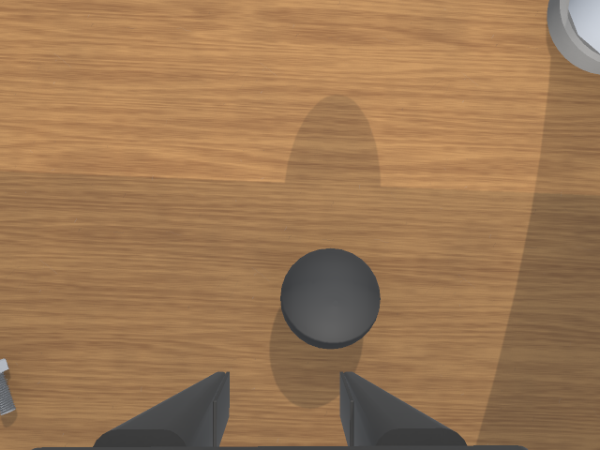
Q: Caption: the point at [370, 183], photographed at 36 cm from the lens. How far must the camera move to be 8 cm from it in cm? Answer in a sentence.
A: Going by the figure you gave, it's 28 cm.
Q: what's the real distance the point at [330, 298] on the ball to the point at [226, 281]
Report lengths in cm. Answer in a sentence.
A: Between the point at [330, 298] on the ball and the point at [226, 281], the distance is 9.8 cm.
